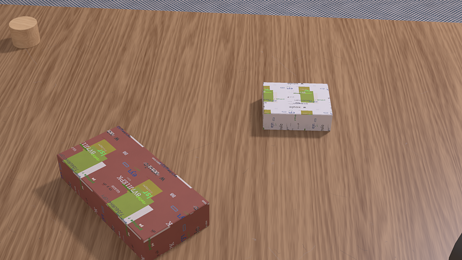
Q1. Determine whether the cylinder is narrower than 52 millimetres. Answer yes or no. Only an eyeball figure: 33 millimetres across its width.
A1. Yes.

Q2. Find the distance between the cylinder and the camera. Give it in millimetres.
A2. 1027

